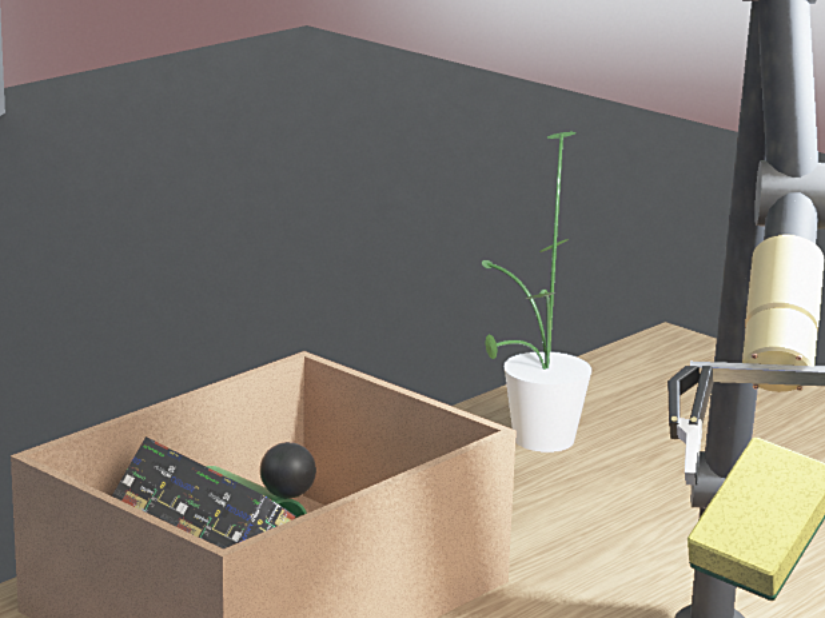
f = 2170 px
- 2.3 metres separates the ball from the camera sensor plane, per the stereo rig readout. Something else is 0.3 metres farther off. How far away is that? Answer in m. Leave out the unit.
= 2.6
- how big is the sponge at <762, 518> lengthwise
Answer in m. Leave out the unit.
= 0.12
